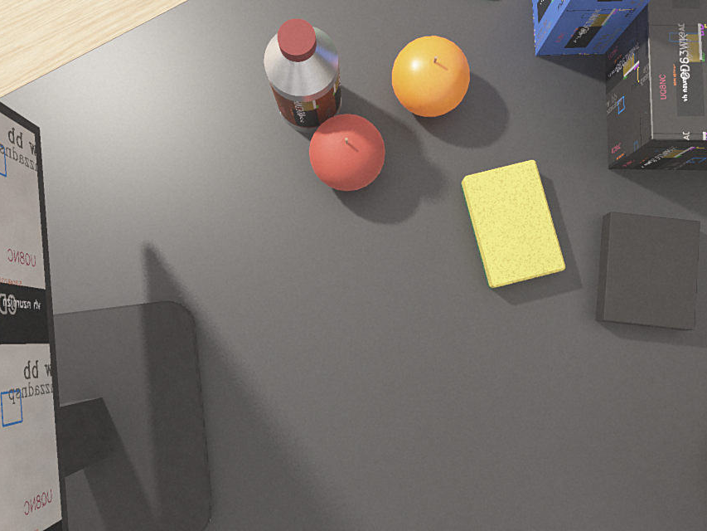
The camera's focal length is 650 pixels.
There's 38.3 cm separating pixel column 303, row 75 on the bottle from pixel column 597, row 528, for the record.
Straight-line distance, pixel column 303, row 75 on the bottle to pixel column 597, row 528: 38.3 cm.
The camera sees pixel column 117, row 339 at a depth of 48.8 cm.
